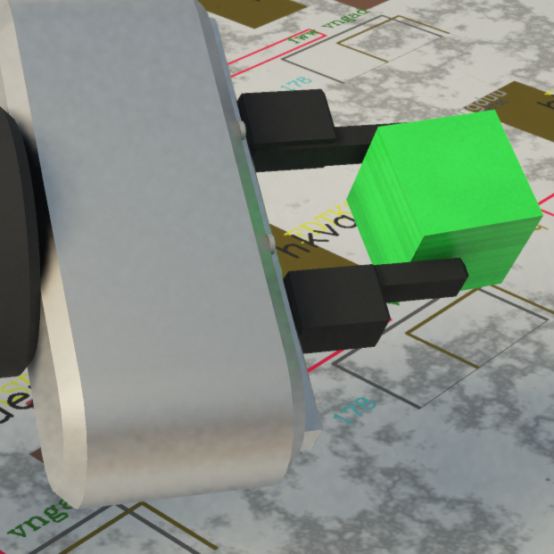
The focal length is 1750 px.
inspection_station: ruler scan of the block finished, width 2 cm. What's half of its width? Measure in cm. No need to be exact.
1 cm
